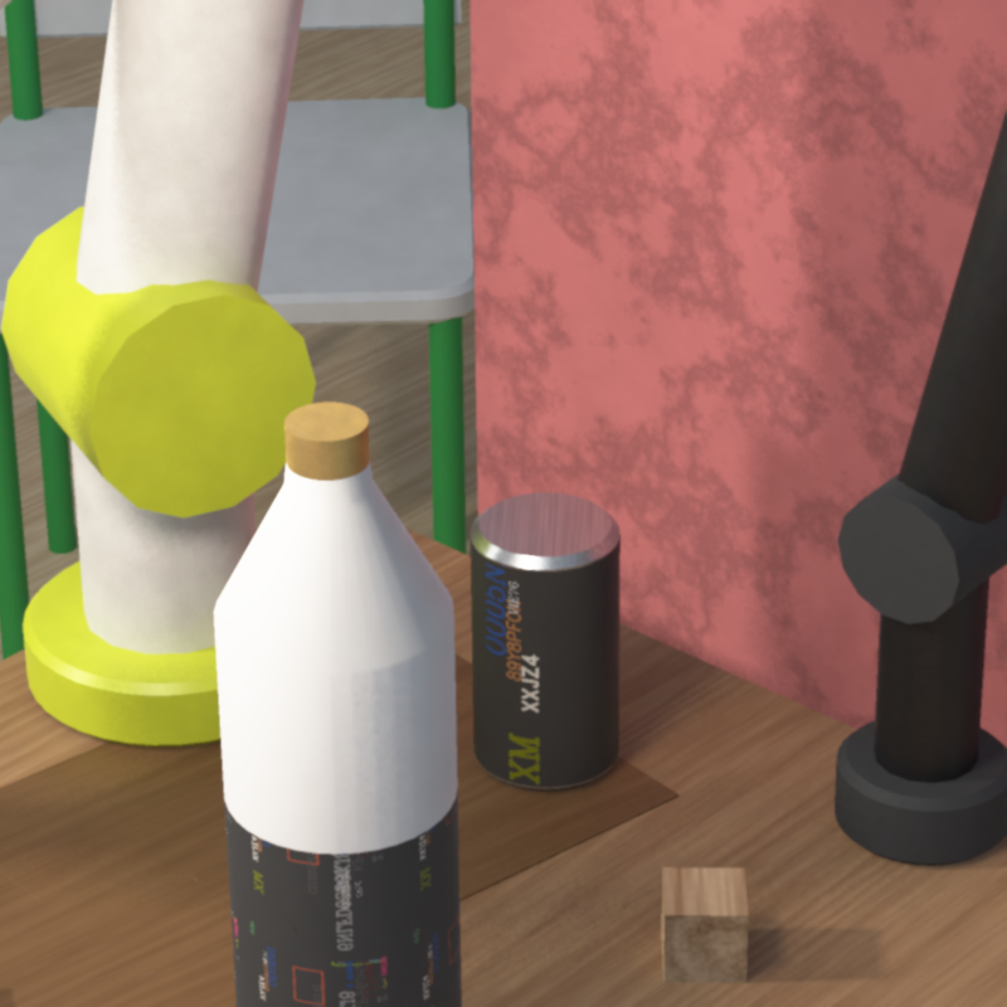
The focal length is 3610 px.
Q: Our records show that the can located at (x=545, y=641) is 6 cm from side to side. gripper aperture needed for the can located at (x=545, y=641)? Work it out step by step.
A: Real span ≈ 6.0 cm (from the question)
There's nothing to calculate: the width is 6.0 cm.
